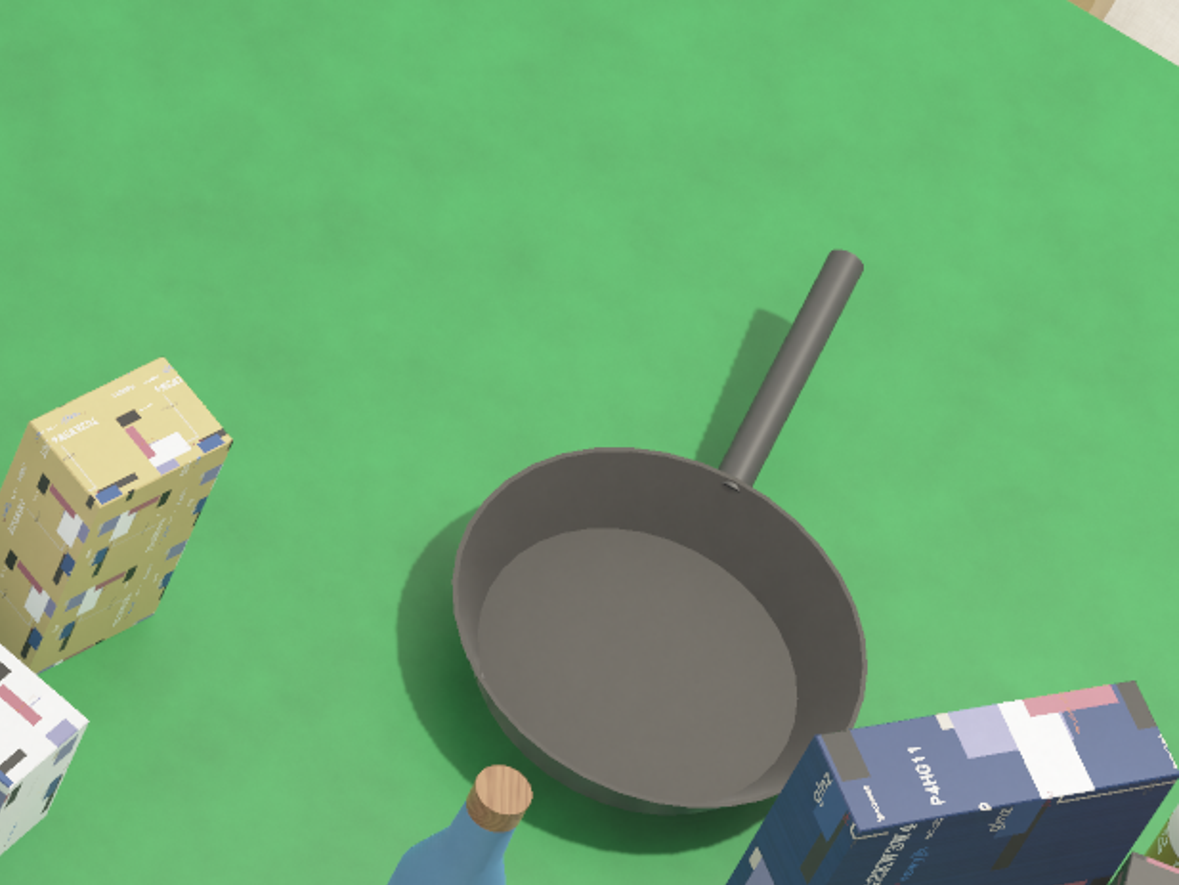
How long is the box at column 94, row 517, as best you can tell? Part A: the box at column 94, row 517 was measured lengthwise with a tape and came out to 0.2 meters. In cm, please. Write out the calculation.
Actual size ≈ 20.0 cm (from the question)
So the length is 20.0 cm.
